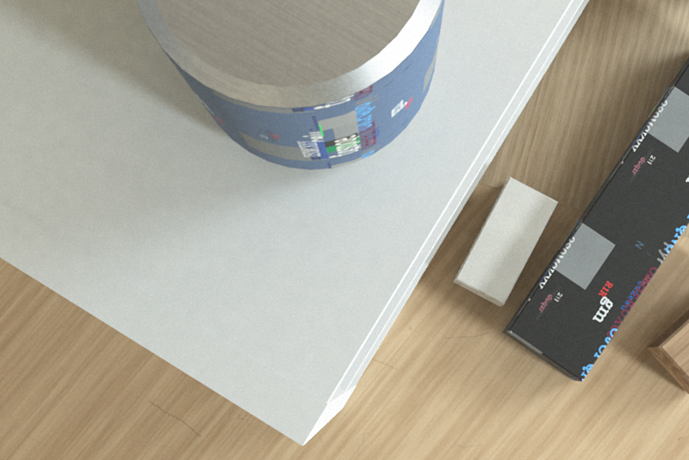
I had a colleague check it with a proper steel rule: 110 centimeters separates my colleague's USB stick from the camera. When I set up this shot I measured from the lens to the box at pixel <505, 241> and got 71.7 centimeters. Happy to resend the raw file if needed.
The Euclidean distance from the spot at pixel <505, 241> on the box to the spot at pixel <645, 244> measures 7.1 centimeters.
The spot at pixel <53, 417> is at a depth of 74.2 centimeters.
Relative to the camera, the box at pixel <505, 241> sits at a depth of 71.7 centimeters.
